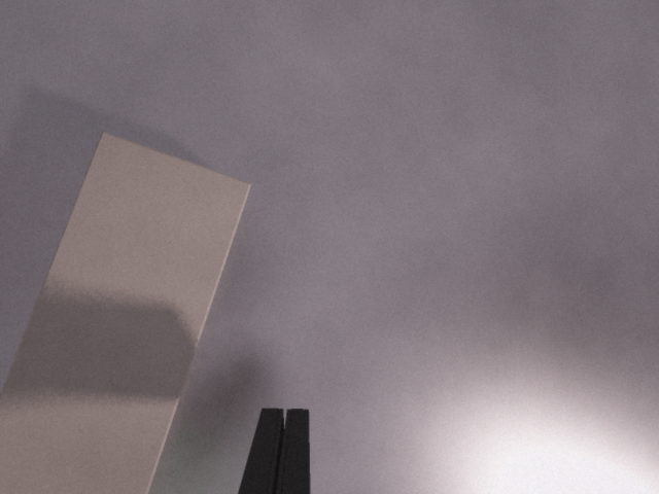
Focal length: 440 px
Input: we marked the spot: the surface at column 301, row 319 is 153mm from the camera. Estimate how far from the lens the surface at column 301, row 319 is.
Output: 153mm.
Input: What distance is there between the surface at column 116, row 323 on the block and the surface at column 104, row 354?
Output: 9mm.
